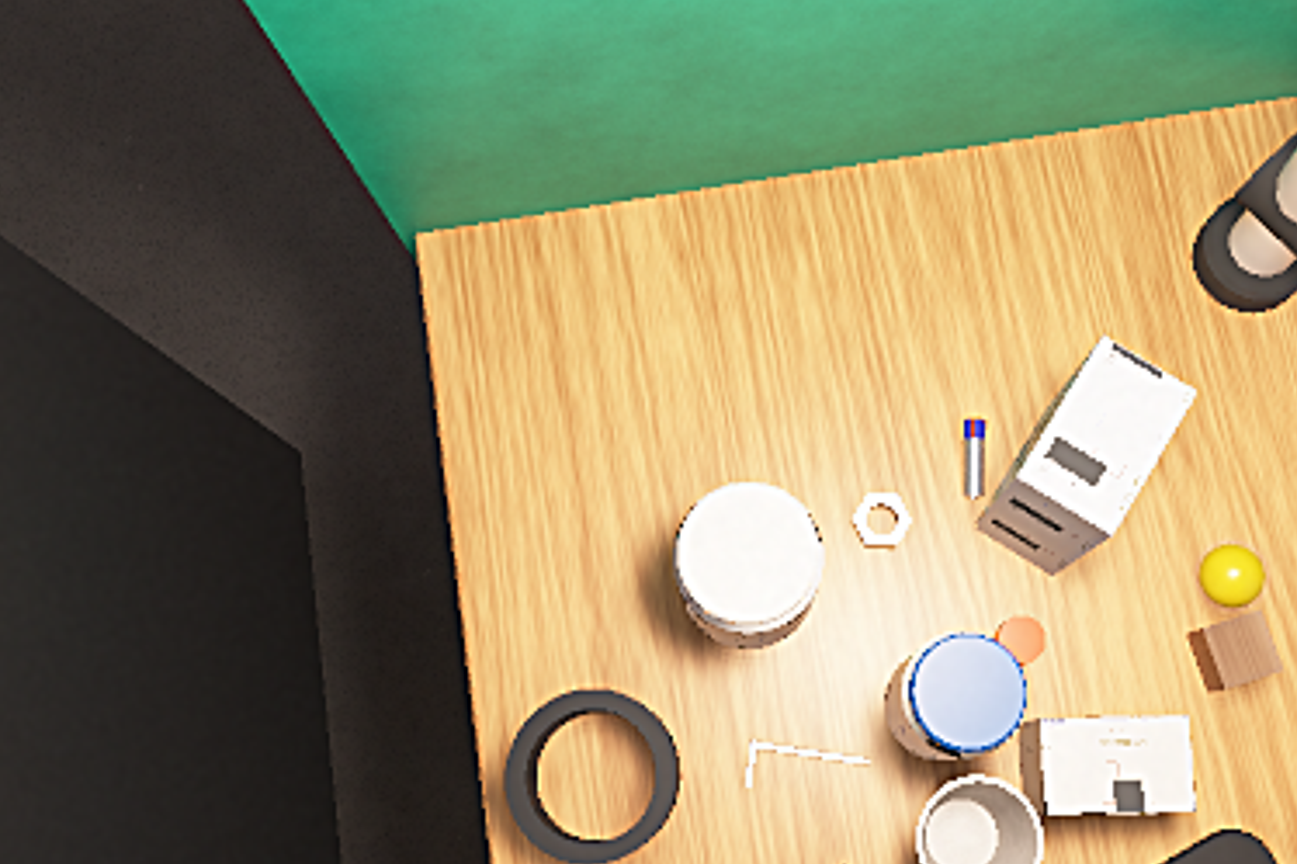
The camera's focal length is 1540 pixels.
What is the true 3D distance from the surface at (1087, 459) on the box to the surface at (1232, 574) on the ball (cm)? 18.1 centimetres
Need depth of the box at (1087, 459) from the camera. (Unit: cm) 82.2 centimetres
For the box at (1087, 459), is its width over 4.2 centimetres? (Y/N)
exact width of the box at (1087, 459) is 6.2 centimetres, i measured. Y
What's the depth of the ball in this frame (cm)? 94 centimetres
